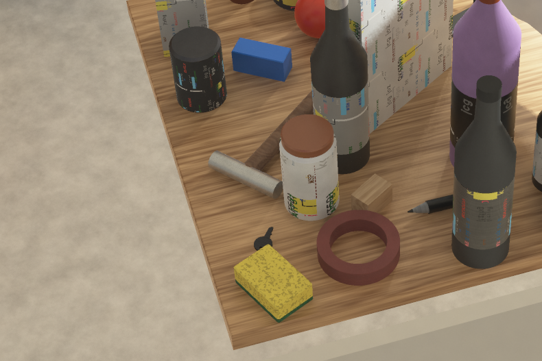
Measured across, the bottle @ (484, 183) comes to 7 cm.
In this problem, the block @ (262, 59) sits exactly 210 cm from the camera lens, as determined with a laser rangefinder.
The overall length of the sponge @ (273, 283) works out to 9 cm.
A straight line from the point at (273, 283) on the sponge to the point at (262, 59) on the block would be 40 cm long.
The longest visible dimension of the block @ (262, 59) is 9 cm.
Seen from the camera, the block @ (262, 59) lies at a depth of 210 cm.
